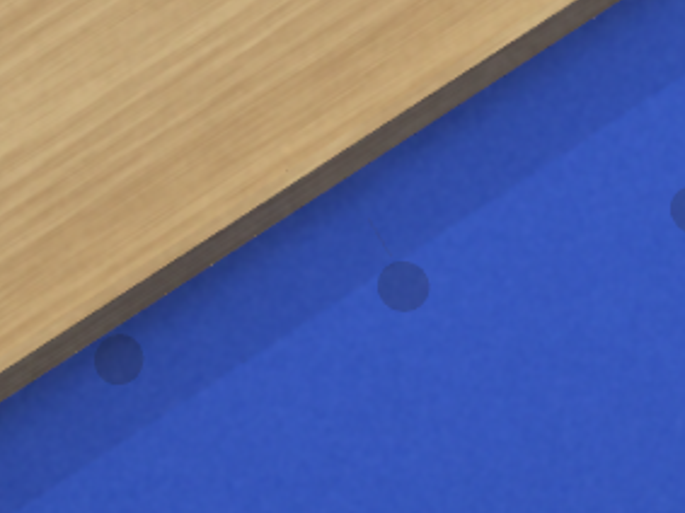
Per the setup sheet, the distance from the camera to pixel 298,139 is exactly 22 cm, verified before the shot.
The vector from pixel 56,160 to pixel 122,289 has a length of 3.7 cm.
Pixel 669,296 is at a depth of 21.6 cm.
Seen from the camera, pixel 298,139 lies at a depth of 22 cm.
